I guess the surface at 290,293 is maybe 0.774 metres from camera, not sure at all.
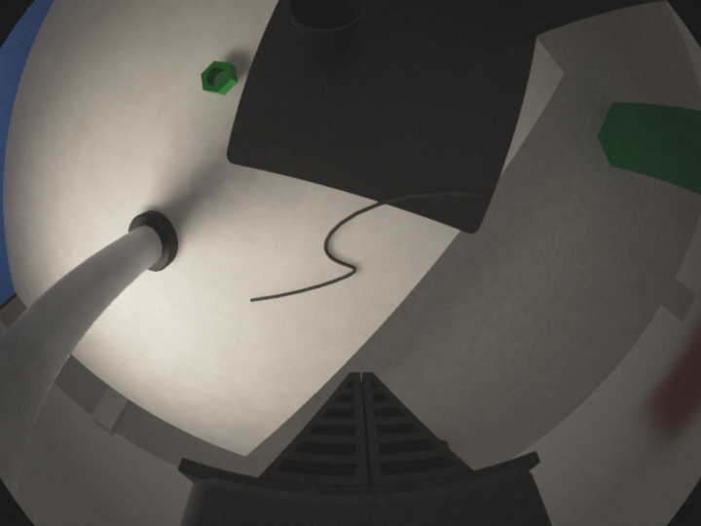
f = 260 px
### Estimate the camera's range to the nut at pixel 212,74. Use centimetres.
21.5 centimeters

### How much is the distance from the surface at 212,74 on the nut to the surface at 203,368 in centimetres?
49.3 centimeters

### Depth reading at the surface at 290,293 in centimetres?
34.7 centimeters

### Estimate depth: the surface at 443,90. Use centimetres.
24.9 centimeters

